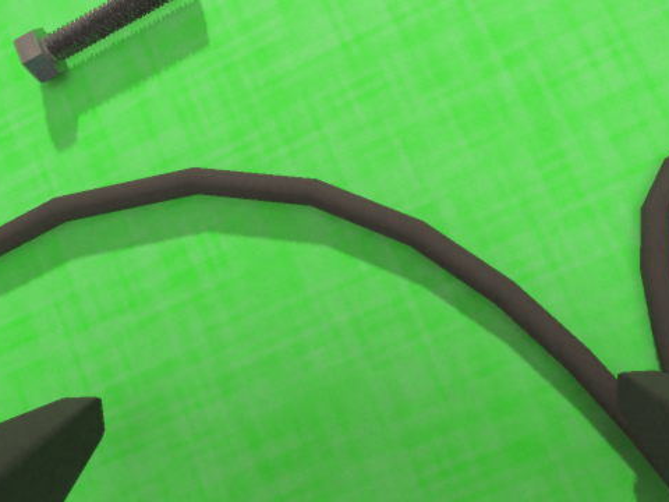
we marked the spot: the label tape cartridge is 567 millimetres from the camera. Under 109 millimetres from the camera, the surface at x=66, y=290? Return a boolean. False
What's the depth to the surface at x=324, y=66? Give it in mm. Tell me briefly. Estimated at 143 millimetres.
